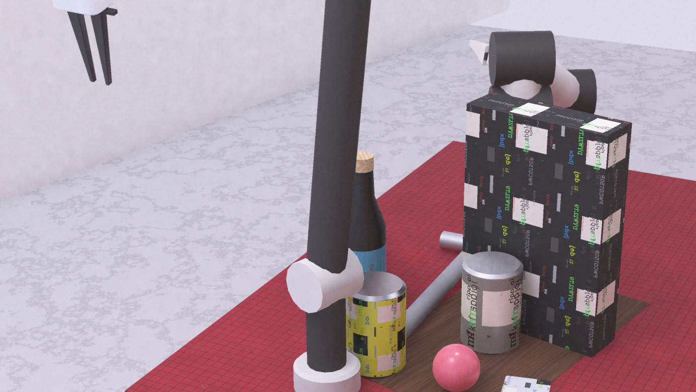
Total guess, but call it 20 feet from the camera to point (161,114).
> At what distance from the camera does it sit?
15.7 feet or so.
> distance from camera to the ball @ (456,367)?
The camera is 4.6 feet from the ball @ (456,367).
